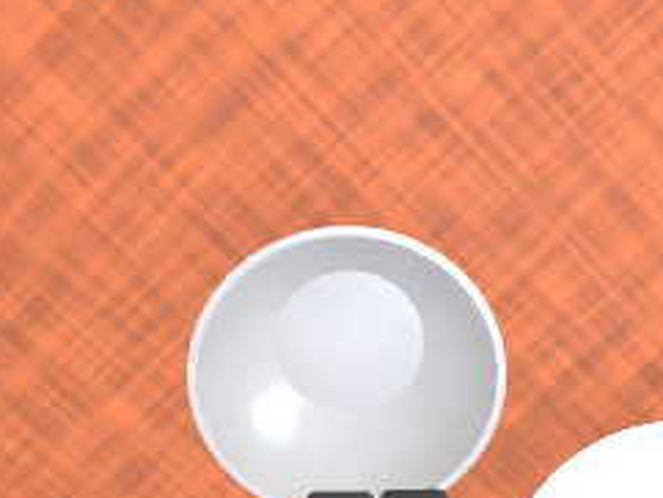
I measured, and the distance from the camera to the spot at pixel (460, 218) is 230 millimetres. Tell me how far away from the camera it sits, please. 230 millimetres
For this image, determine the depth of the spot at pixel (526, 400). approx. 245 millimetres
